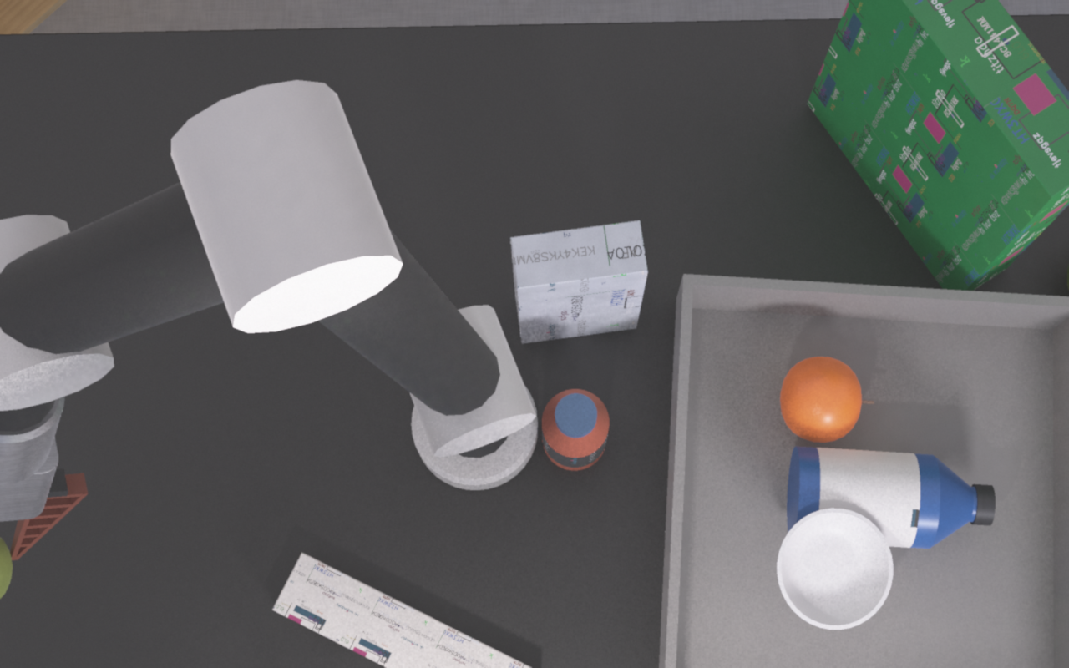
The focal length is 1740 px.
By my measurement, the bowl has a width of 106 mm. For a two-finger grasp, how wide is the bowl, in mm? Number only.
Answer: 106
